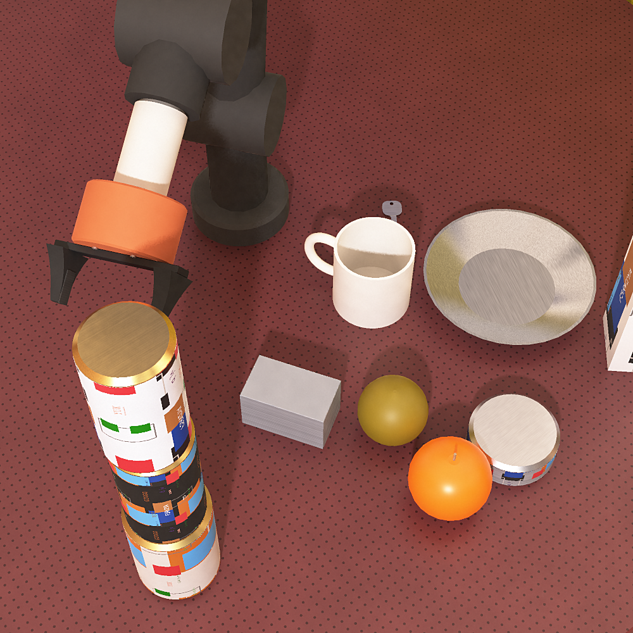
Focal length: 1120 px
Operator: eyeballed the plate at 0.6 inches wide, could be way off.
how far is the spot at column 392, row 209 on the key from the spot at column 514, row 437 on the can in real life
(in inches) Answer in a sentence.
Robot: As the crow flies, the spot at column 514, row 437 on the can to the spot at column 392, row 209 on the key is 12.7 inches.
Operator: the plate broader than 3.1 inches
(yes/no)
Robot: yes
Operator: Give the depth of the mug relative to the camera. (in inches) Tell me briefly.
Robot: The mug sits 46.4 inches from the camera.
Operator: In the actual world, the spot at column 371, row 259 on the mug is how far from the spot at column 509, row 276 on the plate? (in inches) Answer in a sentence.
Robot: The spot at column 371, row 259 on the mug and the spot at column 509, row 276 on the plate are 5.8 inches apart.
